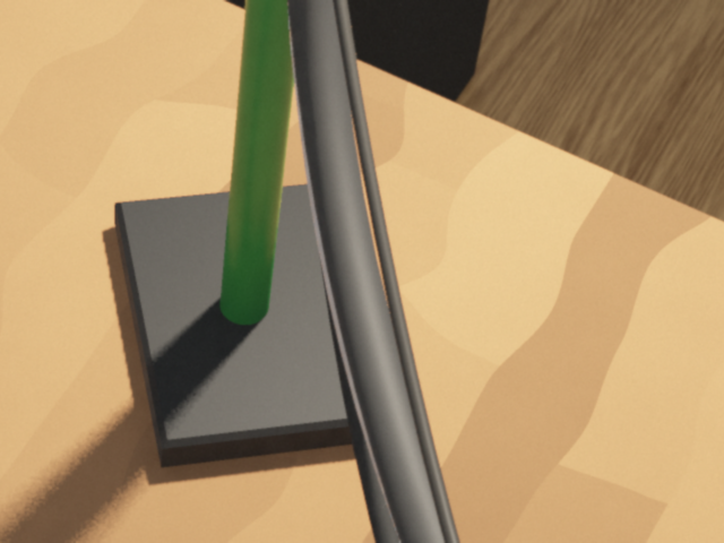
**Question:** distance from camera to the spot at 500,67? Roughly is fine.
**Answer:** 216 cm

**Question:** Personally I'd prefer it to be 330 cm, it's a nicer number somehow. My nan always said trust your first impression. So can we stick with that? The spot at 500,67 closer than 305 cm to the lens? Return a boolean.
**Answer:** true

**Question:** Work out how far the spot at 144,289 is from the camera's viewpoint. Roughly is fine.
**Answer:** 76 cm

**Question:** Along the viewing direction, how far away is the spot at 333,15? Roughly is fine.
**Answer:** 59 cm

